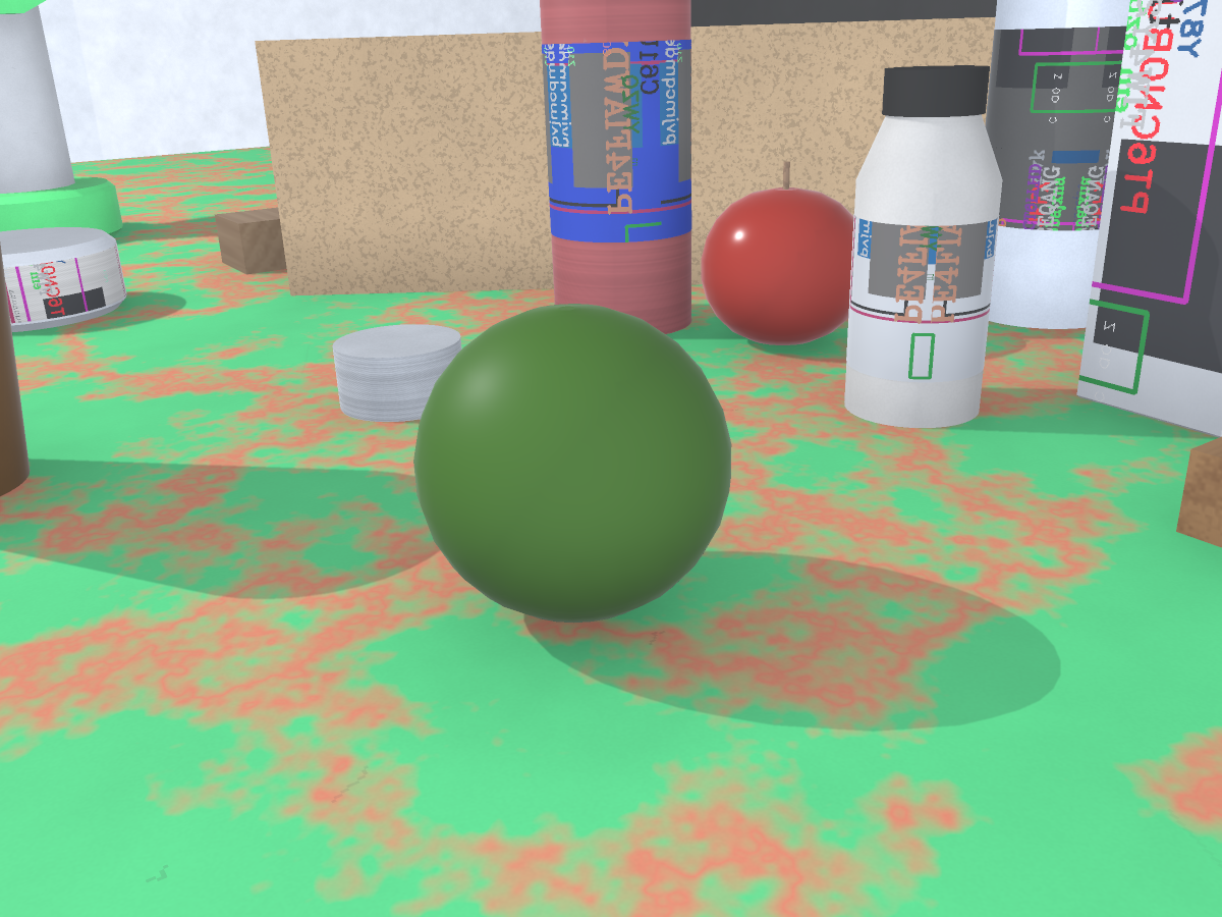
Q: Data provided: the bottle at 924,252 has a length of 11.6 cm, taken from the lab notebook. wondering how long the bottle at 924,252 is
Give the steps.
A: True size = 11.6 cm (from the question)
No estimate is needed, so the answer is 11.6 cm.
